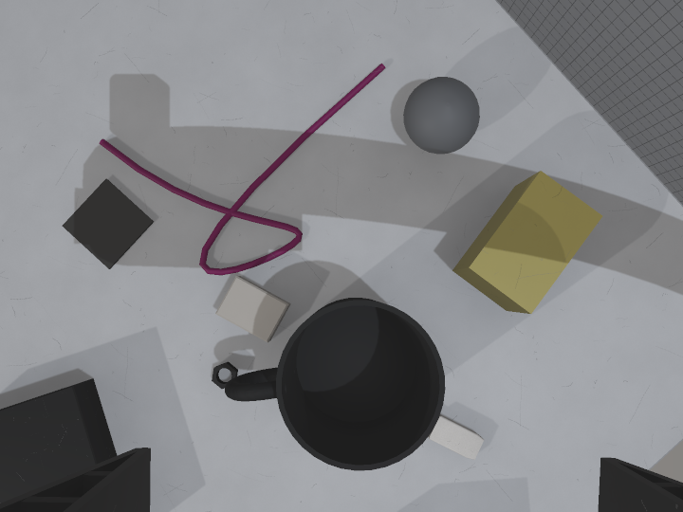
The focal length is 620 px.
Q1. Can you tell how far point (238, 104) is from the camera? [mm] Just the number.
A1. 450

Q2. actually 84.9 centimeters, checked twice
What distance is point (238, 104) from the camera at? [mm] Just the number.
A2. 849

